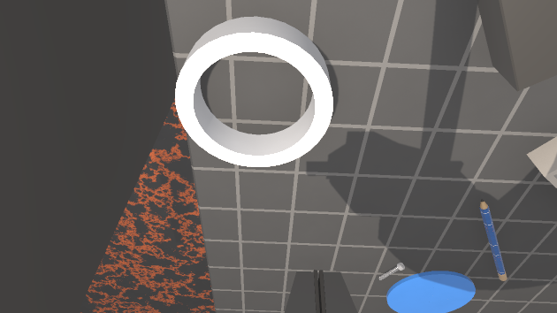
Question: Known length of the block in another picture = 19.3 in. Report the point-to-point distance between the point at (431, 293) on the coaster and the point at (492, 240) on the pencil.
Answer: approximately 4.3 in

